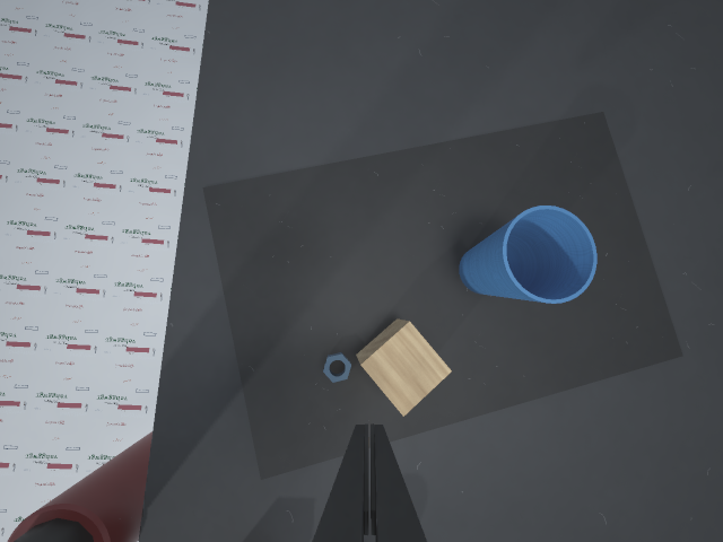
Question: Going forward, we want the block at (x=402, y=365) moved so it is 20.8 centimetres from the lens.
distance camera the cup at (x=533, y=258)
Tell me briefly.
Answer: The camera is 31 centimetres from the cup at (x=533, y=258).

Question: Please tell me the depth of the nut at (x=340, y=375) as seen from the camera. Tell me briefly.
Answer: Its depth is about 32 centimetres.

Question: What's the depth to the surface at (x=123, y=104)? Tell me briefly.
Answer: 105.6 centimetres from the camera.

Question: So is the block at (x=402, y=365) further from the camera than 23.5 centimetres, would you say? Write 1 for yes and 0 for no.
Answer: 1

